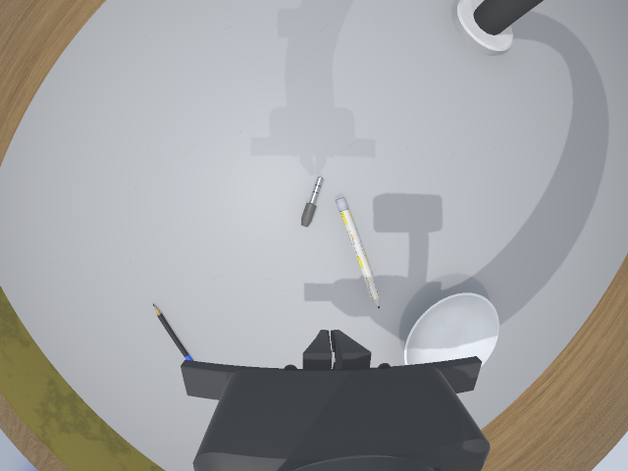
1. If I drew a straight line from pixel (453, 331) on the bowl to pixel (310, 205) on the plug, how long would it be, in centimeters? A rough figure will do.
About 24 centimetres, straight-line.
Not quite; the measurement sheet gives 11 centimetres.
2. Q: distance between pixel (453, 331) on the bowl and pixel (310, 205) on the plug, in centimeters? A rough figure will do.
11 centimetres
